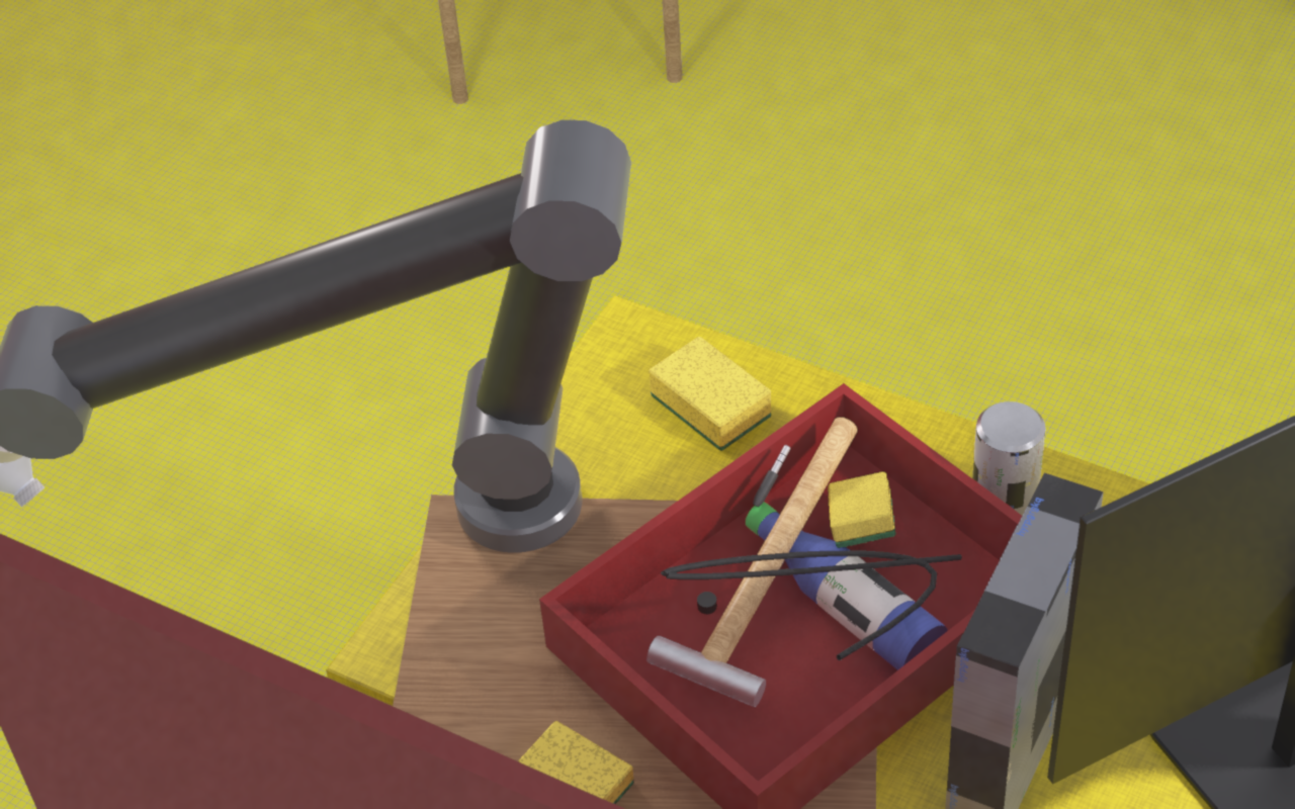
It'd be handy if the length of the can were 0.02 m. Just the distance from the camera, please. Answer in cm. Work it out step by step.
Actual size ≈ 9.8 cm
Edges: (1003, 501), (1013, 401)
Size in pixels = √((1013 - 1003)² + (501 - 401)²) = 100 px
Focal length ≈ 2360 px
Distance from the camera = focal length × actual size / size in pixels = 2360 × 9.8 / 100 = 231.3 cm
